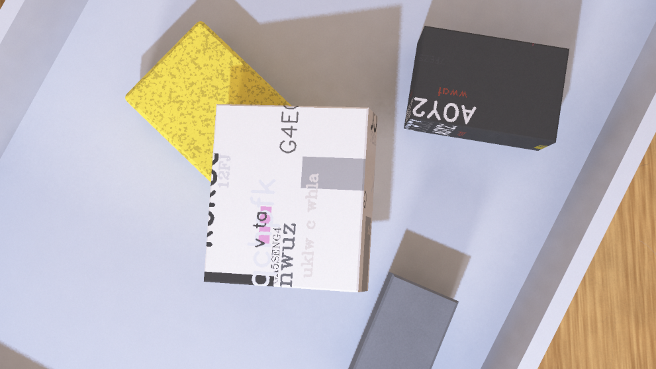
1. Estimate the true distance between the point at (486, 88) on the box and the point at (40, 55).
0.234 m
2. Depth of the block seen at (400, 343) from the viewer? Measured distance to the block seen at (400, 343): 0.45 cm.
About 0.451 m, going by the photo. Is 0.45 cm a typo?
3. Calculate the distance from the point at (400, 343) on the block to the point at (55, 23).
0.244 m
